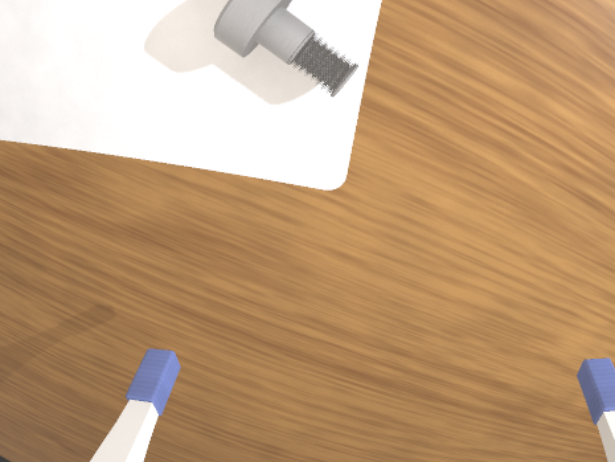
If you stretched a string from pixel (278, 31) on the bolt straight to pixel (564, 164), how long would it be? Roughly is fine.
16 centimetres
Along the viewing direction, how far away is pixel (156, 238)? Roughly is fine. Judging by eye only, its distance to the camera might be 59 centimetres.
29 centimetres
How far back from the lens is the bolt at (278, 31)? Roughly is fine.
18 centimetres
